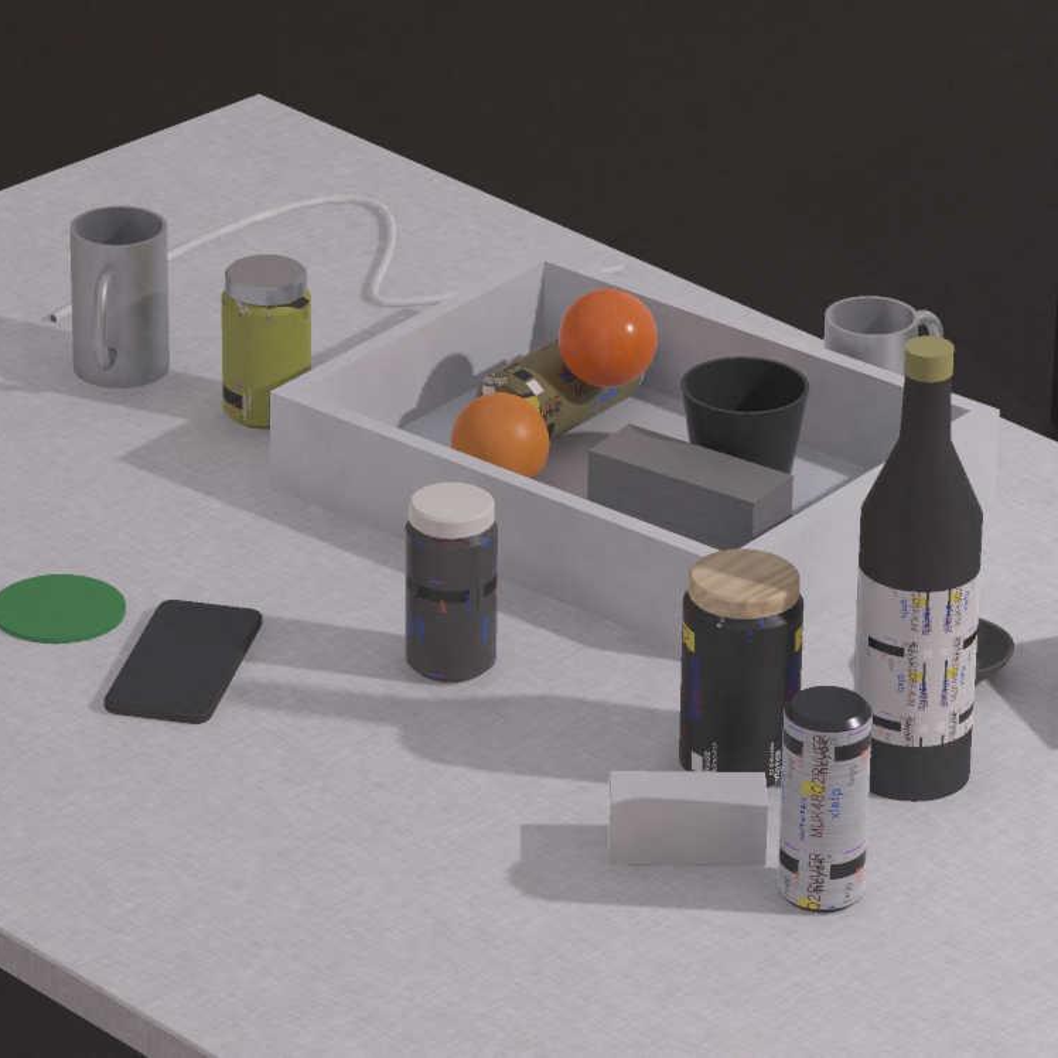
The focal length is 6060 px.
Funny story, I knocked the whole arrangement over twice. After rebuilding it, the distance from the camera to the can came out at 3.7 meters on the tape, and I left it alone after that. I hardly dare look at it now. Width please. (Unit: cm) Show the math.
Distance from the camera = 370.0 cm (as stated)
Edge pixels: (781, 797), (867, 800)
Size in the image = sqrt((867 - 781)**2 + (800 - 797)**2) = 86 px
Actual size = distance from the camera * size in the image / focal length = 370.0 * 86 / 6060 = 5.3 cm
